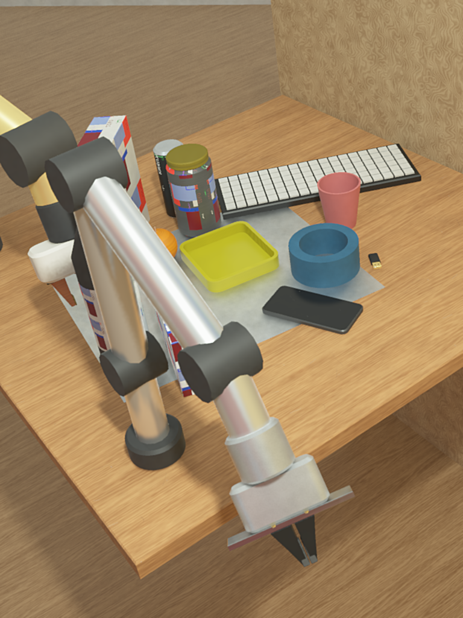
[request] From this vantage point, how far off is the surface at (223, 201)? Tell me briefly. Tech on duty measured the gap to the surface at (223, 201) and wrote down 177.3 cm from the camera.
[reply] That's 177.3 cm.
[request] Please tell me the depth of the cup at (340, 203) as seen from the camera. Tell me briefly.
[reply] 160.5 cm.
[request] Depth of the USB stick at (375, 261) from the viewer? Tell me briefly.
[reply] It's 155 cm away.
